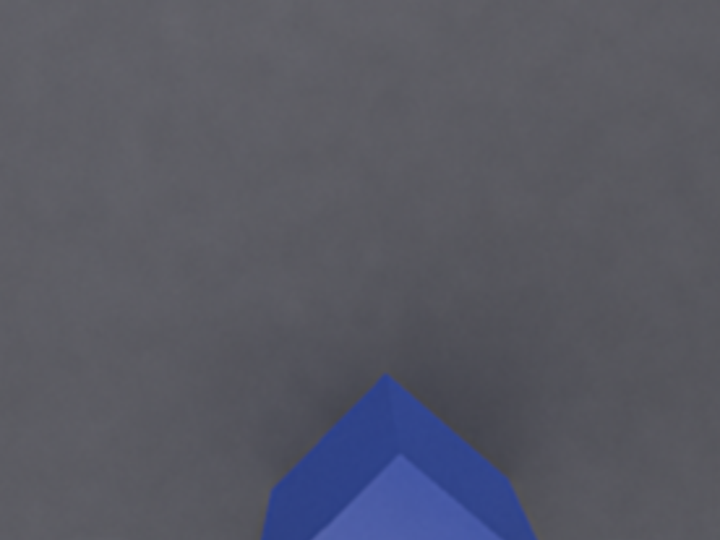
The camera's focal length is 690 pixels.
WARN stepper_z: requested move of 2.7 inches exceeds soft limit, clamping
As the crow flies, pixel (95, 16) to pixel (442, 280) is 2.4 inches.
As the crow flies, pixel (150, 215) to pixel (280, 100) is 1 inch.
